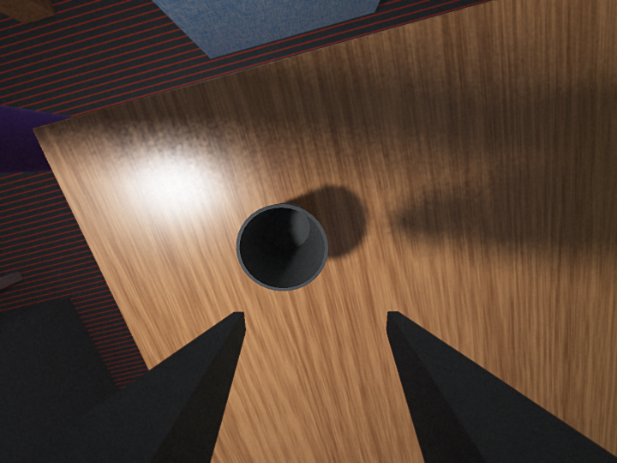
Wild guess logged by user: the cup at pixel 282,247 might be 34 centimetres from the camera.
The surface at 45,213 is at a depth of 124 centimetres.
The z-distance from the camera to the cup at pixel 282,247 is 31 centimetres.
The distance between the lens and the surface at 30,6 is 97 centimetres.
